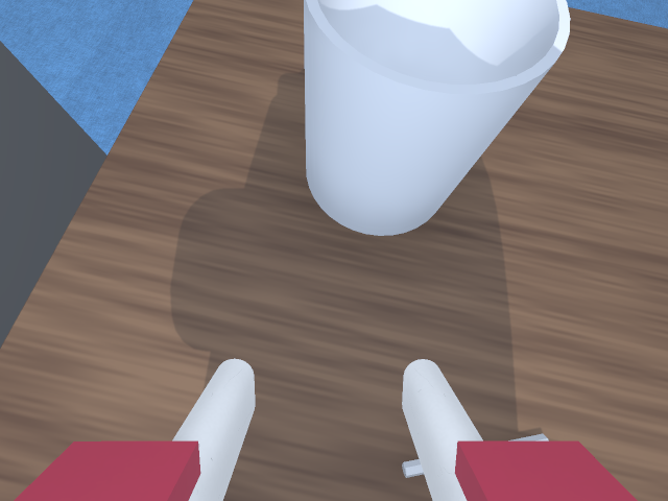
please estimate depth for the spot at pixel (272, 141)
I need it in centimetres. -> 17.2 centimetres
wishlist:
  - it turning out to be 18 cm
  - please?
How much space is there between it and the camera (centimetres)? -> 17.2 centimetres
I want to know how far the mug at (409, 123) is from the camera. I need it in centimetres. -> 8.7 centimetres
